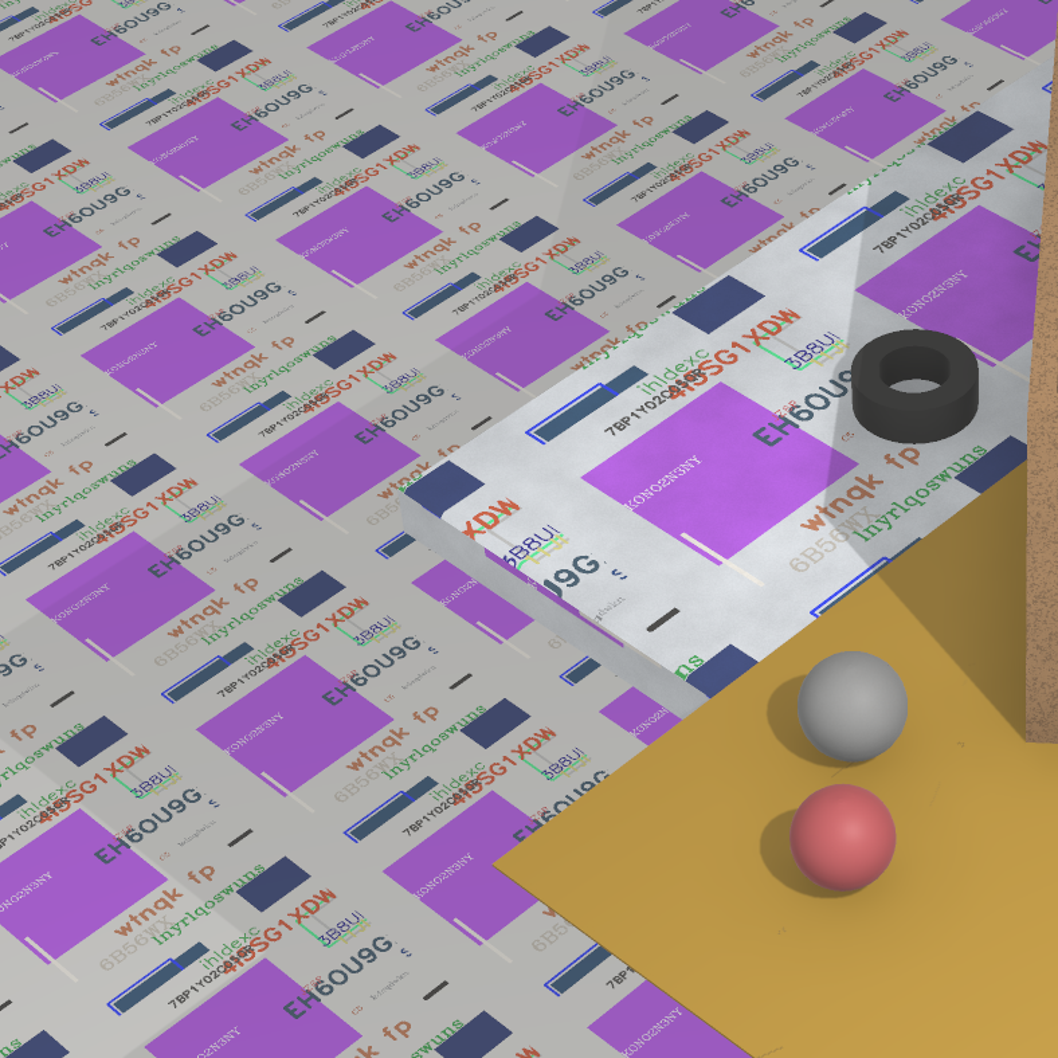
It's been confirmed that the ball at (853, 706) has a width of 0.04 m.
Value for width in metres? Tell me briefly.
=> 0.04 m
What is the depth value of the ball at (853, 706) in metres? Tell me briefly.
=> 1.21 m from the camera.
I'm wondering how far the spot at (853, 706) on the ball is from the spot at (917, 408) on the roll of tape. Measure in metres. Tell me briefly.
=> 0.19 m
